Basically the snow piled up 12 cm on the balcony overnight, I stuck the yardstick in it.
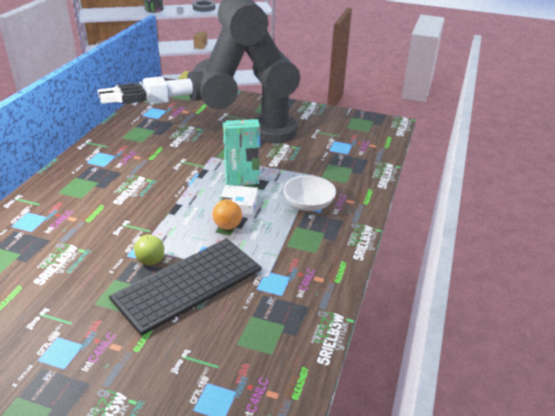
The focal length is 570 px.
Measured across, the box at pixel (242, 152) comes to 9 cm.
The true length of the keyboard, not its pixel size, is 30 cm.
